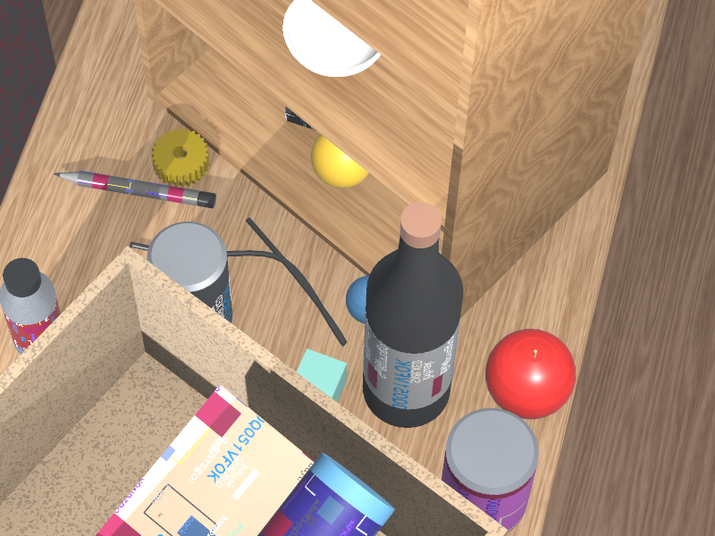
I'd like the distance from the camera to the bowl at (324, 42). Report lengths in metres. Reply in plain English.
The range from the camera to the bowl at (324, 42) is 1.68 metres.

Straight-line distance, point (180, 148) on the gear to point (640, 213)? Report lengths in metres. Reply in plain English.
The direct distance between point (180, 148) on the gear and point (640, 213) works out to 1.13 metres.

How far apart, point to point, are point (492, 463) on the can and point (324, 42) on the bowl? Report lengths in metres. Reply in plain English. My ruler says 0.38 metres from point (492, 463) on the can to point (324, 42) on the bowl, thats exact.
Point (492, 463) on the can and point (324, 42) on the bowl are 0.38 metres apart.

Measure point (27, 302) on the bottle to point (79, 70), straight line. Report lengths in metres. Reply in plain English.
The distance from point (27, 302) on the bottle to point (79, 70) is 0.31 metres.

